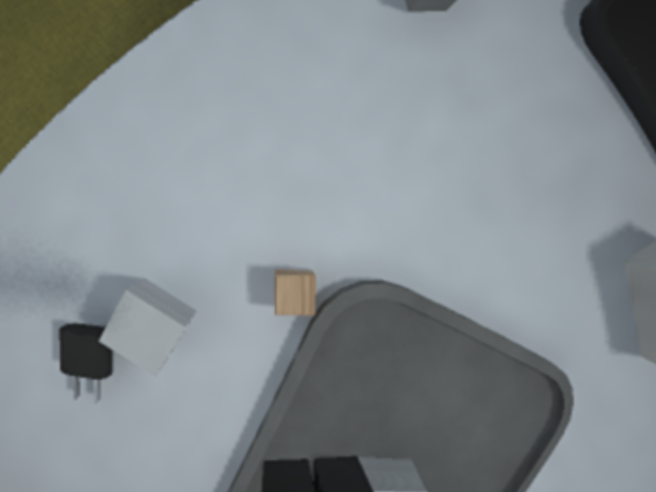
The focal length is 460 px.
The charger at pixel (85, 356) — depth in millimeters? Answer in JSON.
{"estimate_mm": 202}
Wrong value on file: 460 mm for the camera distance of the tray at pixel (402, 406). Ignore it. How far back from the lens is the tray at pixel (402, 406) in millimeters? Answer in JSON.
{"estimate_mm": 240}
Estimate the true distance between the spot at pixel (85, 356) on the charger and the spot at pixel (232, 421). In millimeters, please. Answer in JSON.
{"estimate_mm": 88}
